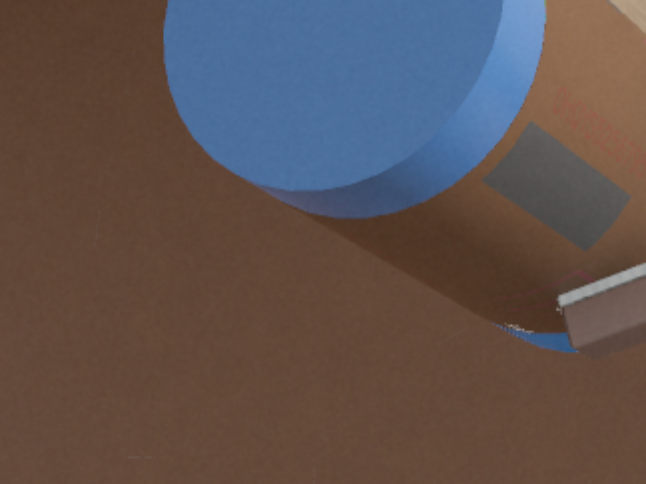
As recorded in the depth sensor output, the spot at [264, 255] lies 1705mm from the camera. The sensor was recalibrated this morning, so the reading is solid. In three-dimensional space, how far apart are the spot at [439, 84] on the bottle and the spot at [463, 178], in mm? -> 18 mm
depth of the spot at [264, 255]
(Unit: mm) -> 1705 mm
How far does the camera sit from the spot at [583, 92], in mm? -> 433 mm
